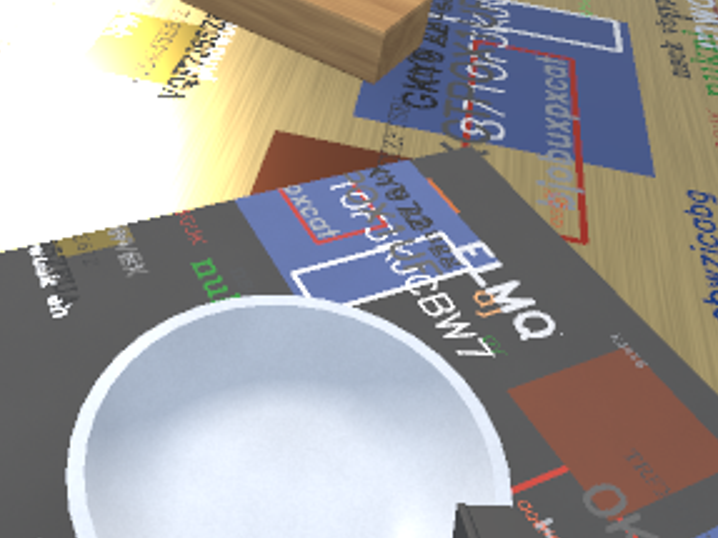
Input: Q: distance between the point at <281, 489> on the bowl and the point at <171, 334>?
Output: Approx. 3.8 cm
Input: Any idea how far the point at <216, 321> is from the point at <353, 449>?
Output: Approx. 3.9 cm
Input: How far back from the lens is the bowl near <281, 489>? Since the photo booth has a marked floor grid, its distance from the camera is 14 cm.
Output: 14 cm
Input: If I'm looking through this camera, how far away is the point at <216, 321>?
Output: Approx. 15 cm
